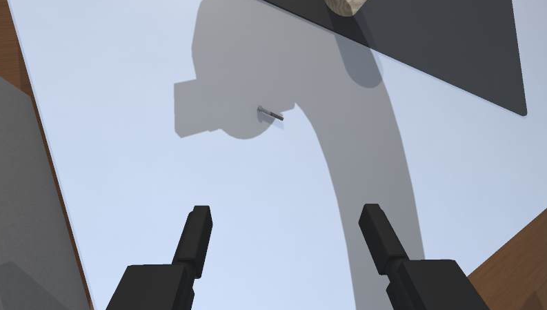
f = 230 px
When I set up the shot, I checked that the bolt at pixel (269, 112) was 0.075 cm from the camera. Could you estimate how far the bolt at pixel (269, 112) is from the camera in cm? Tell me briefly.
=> Roughly 18.5 cm. The 0.075 cm figure must have the wrong number or unit.
